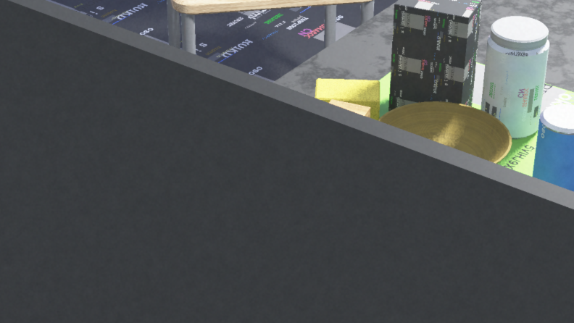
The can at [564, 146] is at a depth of 5.4 ft.
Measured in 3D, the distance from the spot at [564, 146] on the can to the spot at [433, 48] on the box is 0.9 ft.
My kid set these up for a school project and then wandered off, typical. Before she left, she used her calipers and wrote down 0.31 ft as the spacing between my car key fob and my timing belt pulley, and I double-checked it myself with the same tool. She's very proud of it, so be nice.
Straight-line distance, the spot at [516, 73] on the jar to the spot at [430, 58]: 0.4 ft.
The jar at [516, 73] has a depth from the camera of 5.8 ft.
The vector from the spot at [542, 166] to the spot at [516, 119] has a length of 0.5 ft.
